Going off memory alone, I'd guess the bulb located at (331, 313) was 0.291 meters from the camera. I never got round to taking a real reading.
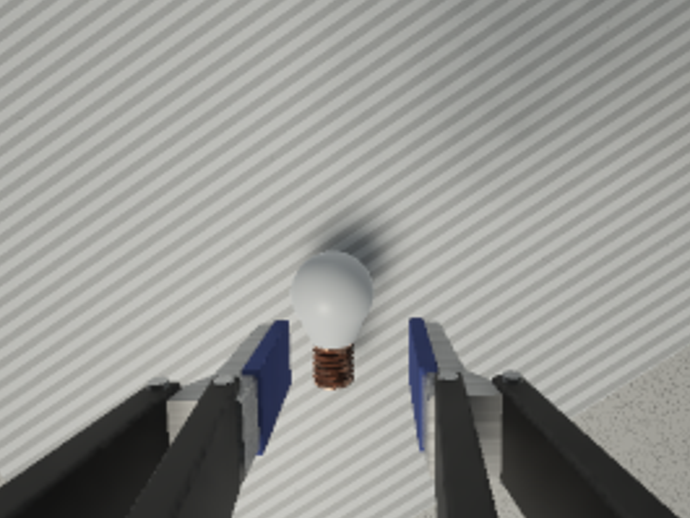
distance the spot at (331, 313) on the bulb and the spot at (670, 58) Approximately 0.264 meters.
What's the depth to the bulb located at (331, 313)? Roughly 0.266 meters.
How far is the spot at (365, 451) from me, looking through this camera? 0.334 meters from the camera.
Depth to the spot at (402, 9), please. Roughly 0.276 meters from the viewpoint.
